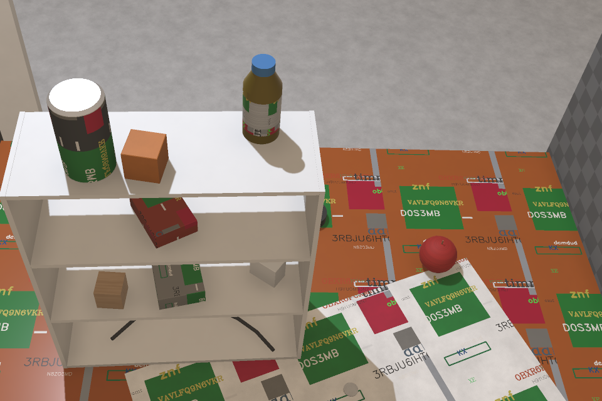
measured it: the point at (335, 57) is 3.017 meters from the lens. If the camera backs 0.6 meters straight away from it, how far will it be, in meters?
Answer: 3.617 meters
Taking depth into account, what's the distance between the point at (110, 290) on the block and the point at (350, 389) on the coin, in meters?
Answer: approx. 0.44 meters
